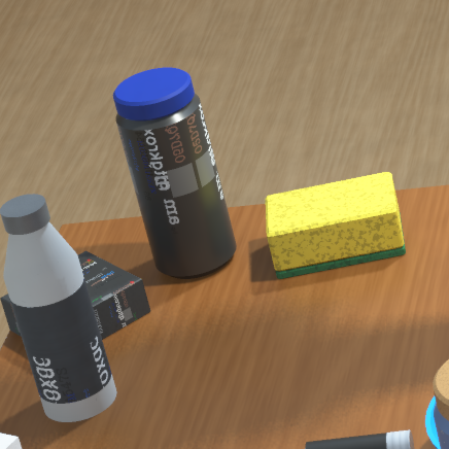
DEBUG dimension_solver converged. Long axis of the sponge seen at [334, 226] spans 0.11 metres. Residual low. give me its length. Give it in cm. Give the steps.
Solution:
Physical size = 11.0 cm (your figure)
There's nothing to calculate: the length is 11.0 cm.
